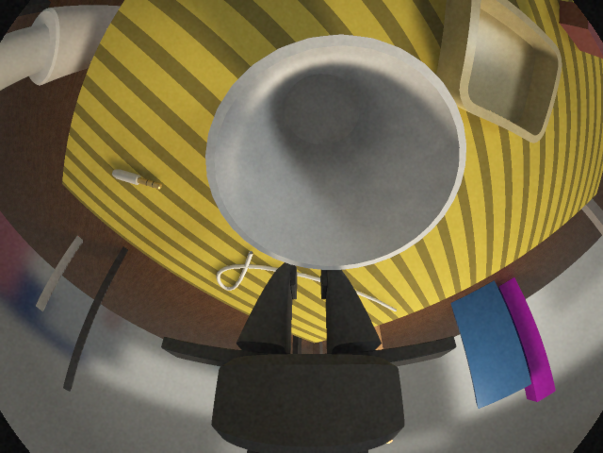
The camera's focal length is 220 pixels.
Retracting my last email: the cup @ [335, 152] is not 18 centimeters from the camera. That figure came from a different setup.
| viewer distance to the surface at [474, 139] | 15 centimeters |
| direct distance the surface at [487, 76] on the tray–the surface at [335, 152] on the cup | 16 centimeters |
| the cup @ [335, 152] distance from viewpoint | 15 centimeters |
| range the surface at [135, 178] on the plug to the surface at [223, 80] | 14 centimeters |
